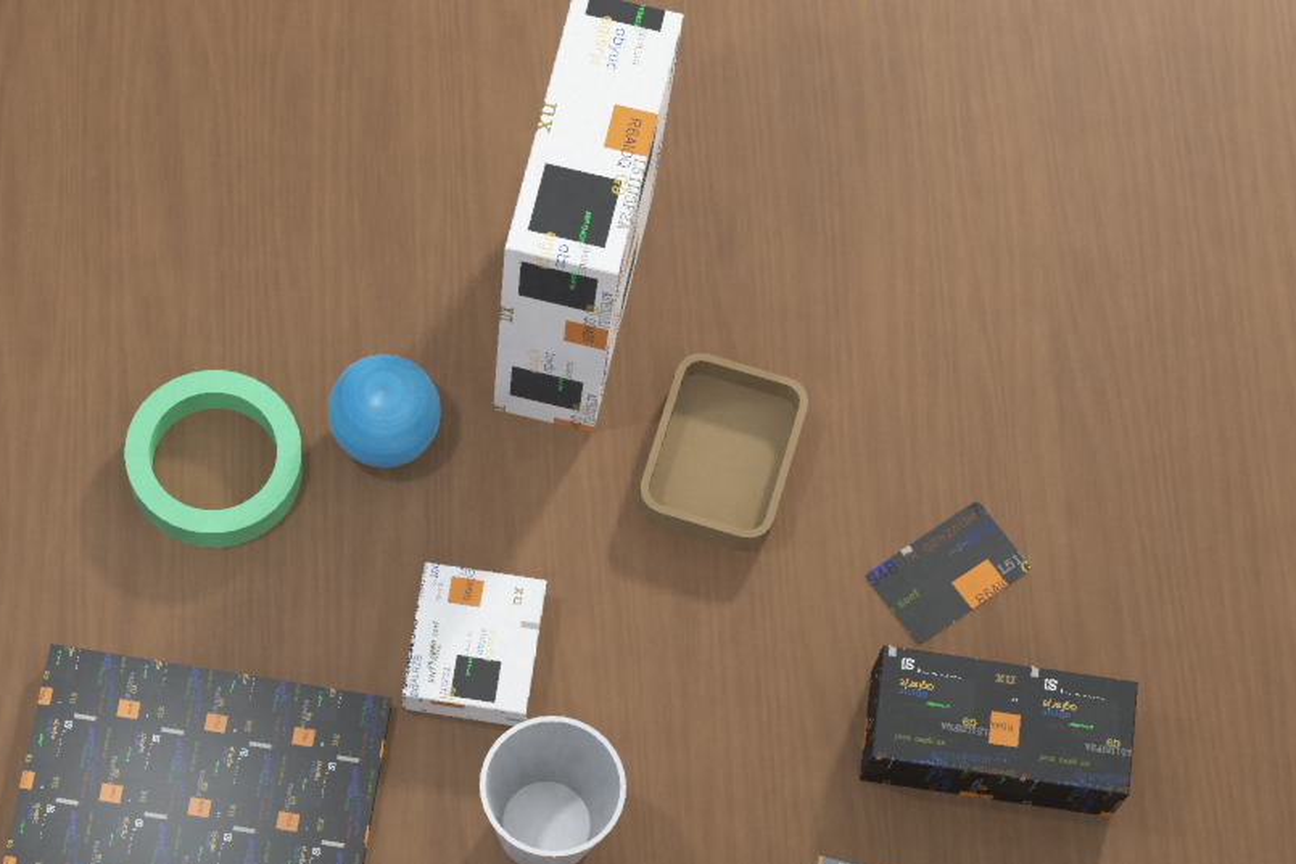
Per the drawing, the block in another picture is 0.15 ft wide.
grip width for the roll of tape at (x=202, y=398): 0.3 ft
